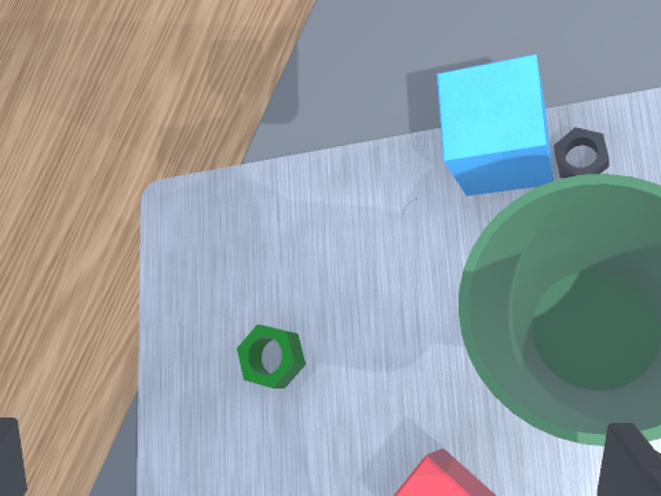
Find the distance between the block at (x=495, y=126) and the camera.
Roughly 9.8 inches from the viewpoint.

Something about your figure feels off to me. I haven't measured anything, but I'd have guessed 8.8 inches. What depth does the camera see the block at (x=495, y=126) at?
9.8 inches.

